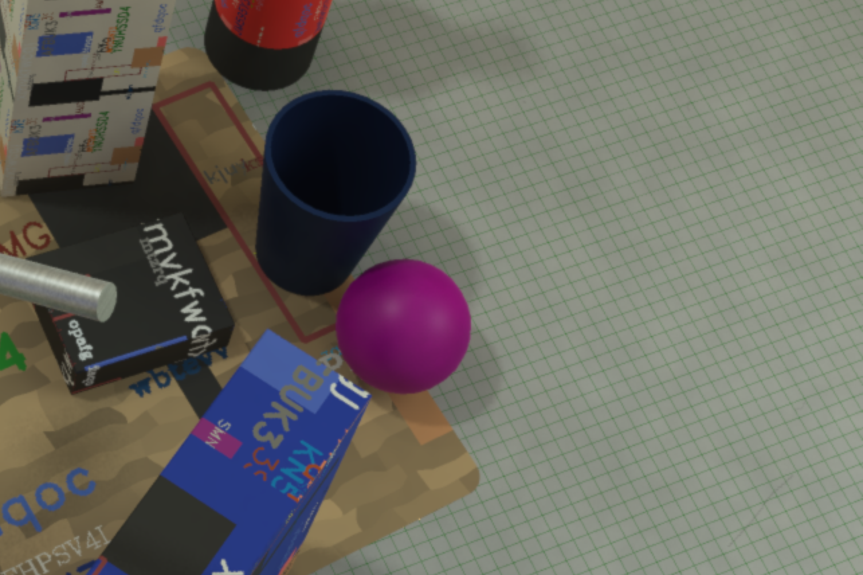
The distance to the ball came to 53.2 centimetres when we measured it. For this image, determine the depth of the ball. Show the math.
Distance ~ 53.2 cm (as stated)
So the depth is 53.2 cm.
